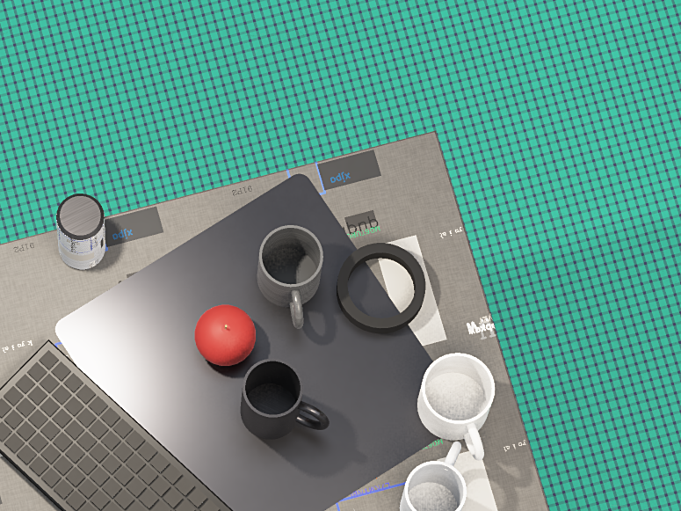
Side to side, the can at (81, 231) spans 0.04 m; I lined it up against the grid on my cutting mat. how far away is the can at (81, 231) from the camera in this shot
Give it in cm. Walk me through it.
True size = 4.0 cm (your figure)
Edge pixels: (57, 232), (104, 230)
Size in pixels = sqrt((104 - 57)**2 + (232 - 230)**2) = 47 px
Focal length ~ 4260 px
Distance = focal length * true size / size in pixels = 4260 * 4.0 / 47 = 362.6 cm
